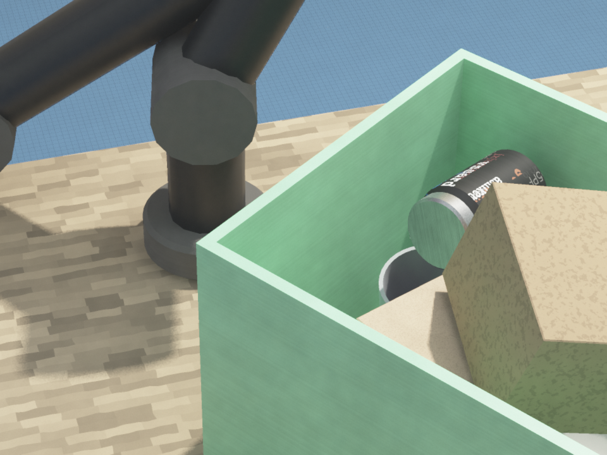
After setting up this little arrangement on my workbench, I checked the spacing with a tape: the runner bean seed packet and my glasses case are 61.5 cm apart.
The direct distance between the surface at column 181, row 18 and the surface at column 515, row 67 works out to 153.4 cm.
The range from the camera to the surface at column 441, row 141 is 136.6 cm.
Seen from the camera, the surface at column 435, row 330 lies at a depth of 119.2 cm.
